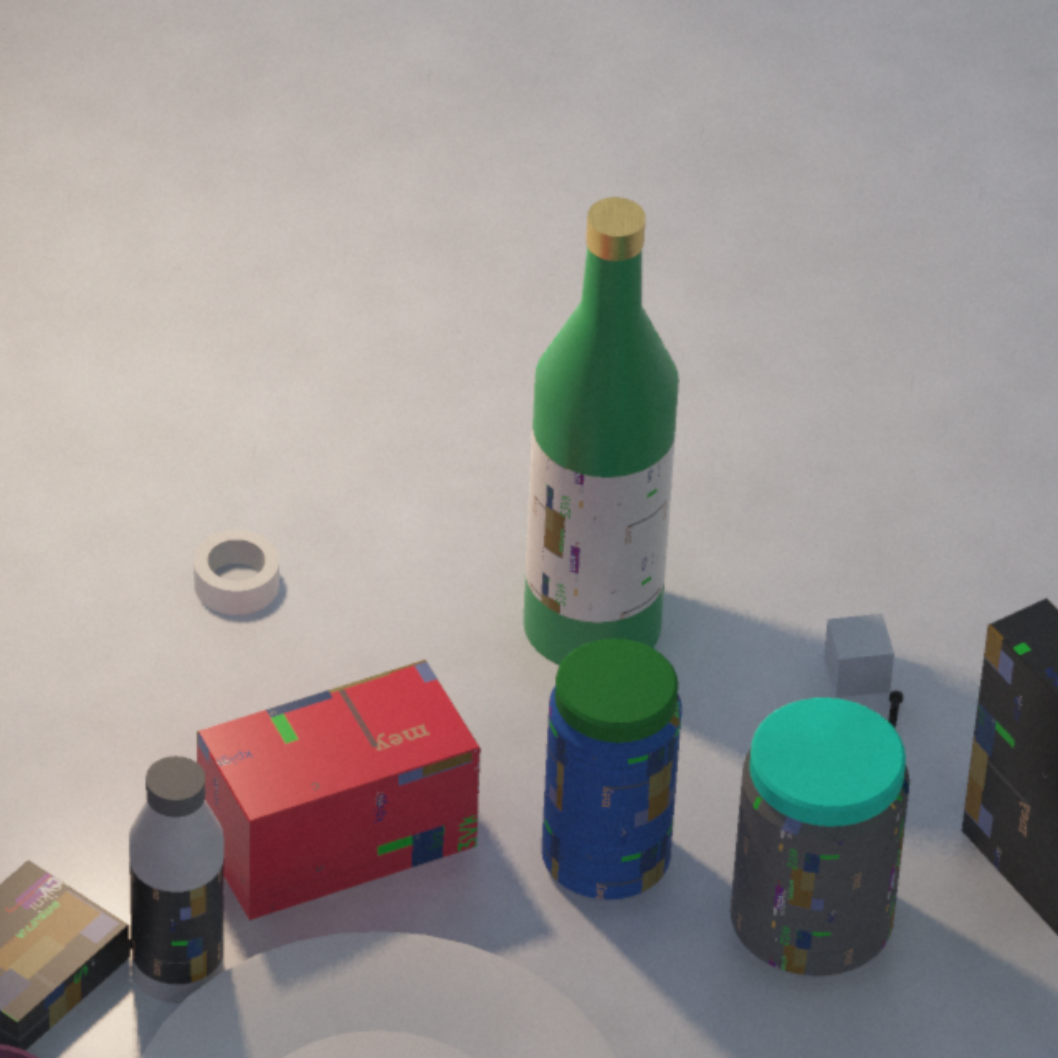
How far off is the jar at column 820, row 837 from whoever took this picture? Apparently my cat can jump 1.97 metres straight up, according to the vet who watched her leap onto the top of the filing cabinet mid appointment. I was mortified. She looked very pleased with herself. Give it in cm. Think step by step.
Real size ≈ 14.8 cm
Edge pixels: (808, 975), (833, 698)
Apparent size = √((833 − 808)² + (975 − 698)²) = 278 px
Focal length ≈ 6040 px
Depth = focal length × real size / apparent size = 6040 × 14.8 / 278 = 321.6 cm
